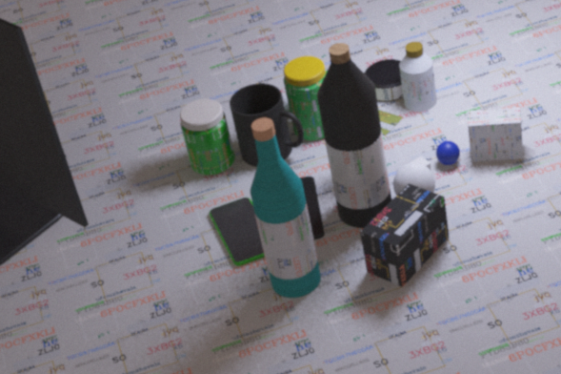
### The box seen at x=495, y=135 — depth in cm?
225

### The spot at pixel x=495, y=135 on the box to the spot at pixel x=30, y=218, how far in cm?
78

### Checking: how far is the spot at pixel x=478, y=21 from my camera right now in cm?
259

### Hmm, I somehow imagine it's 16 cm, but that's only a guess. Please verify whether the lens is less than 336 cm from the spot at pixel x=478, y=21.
yes

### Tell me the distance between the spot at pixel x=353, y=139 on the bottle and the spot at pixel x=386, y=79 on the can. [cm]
37

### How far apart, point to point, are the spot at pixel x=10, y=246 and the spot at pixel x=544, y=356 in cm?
89

